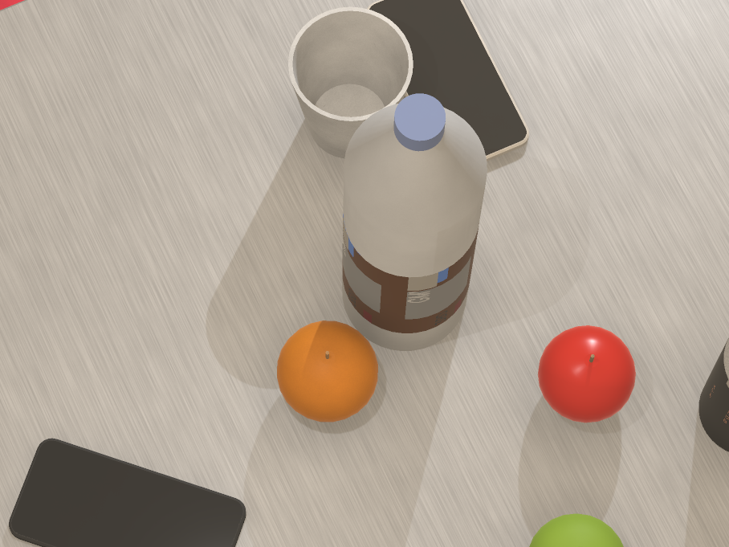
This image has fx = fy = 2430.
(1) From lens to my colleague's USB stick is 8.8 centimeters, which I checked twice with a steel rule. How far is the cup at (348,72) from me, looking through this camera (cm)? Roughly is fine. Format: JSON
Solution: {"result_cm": 174}
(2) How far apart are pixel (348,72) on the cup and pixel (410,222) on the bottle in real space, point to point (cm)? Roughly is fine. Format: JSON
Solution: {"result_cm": 30}
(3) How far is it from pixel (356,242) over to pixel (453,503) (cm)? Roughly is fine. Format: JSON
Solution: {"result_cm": 22}
